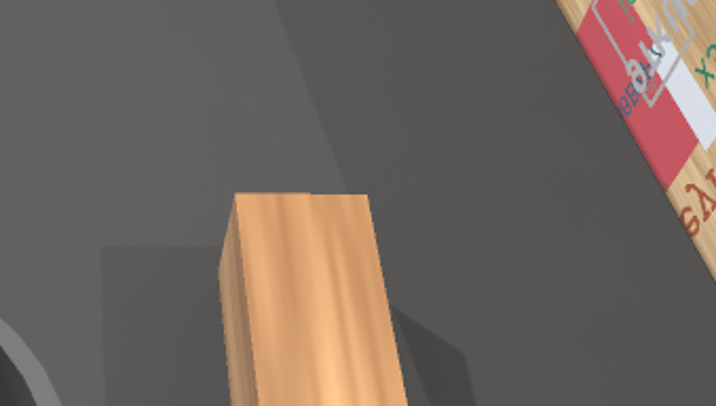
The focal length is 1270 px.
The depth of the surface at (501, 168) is 0.356 m.
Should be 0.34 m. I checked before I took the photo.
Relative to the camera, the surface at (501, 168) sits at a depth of 0.34 m.
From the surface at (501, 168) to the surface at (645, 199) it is 0.038 m.
